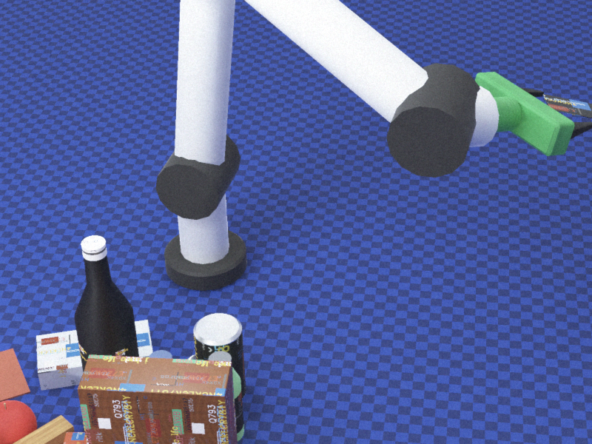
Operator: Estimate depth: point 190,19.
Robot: approximately 1.7 m
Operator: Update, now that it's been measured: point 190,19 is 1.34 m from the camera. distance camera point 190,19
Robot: 1.34 m
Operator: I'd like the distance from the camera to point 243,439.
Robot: approximately 1.33 m
